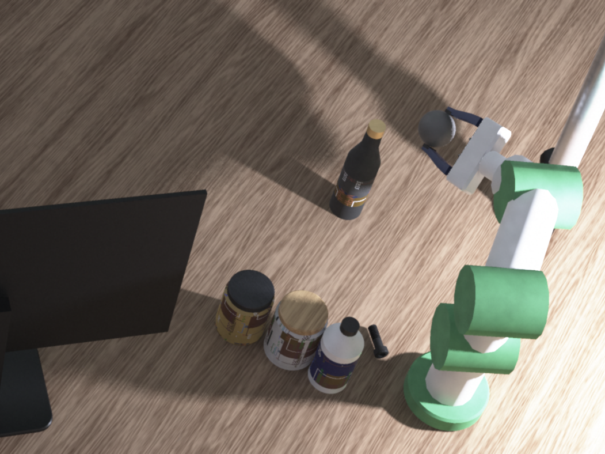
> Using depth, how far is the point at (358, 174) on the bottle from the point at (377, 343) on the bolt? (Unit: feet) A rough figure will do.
1
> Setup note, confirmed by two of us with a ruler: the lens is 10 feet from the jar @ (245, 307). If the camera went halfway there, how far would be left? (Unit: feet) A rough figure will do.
5
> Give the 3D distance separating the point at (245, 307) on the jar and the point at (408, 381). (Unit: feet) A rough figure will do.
1
